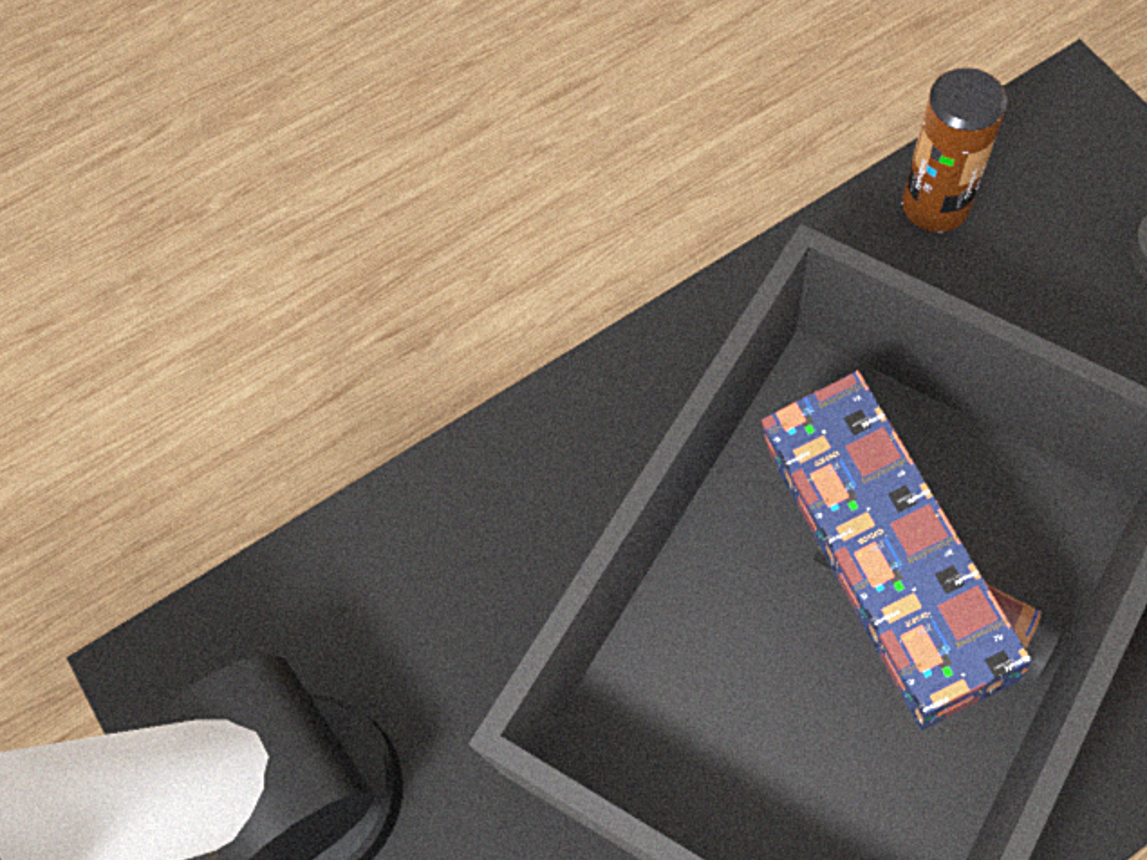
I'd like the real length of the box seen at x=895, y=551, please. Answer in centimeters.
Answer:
Roughly 21.1 centimeters.
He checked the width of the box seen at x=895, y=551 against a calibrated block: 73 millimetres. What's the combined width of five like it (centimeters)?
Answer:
That would be 36.5 centimeters.
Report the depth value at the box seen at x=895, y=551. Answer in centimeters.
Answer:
It's 72.2 centimeters away.
